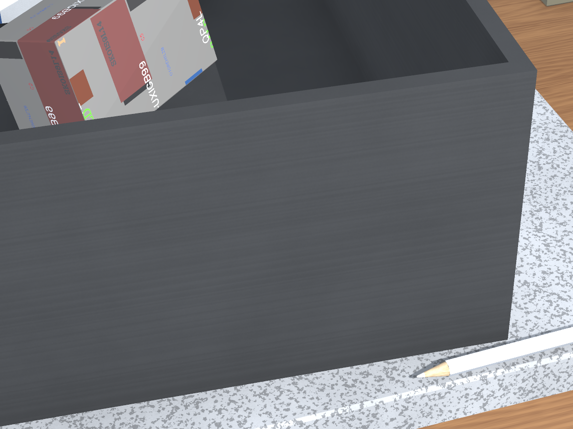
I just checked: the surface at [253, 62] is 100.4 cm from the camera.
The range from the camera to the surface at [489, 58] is 66.4 cm.
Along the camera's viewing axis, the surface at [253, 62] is 100.4 cm out.
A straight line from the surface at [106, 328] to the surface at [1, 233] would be 8.7 cm long.
